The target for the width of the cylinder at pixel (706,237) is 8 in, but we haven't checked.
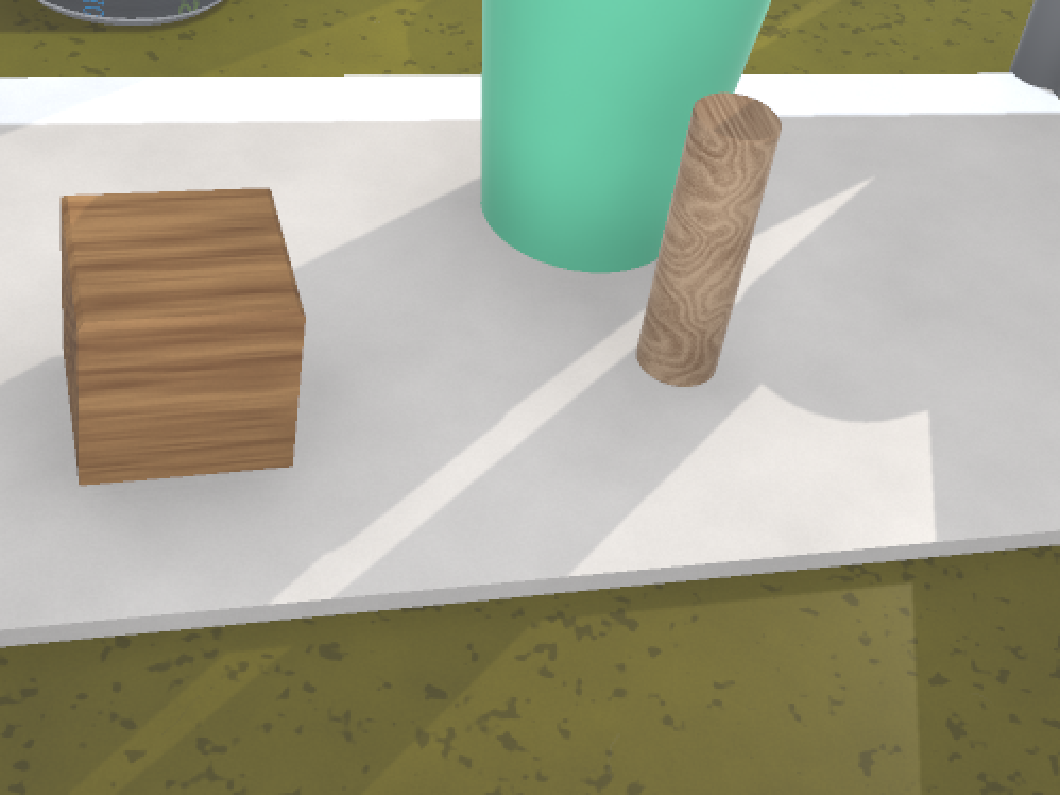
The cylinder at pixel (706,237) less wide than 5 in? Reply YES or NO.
YES

